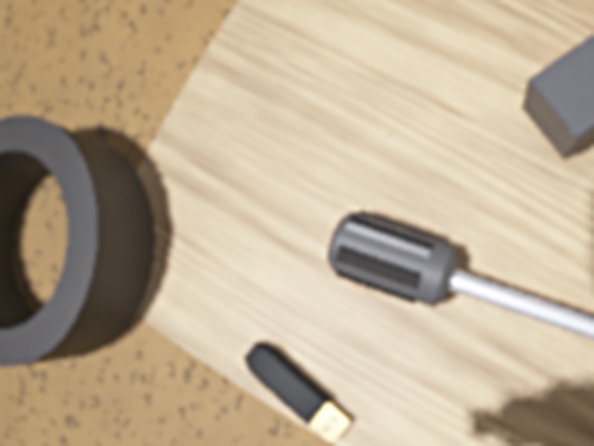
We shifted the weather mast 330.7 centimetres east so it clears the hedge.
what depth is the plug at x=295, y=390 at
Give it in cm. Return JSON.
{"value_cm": 25}
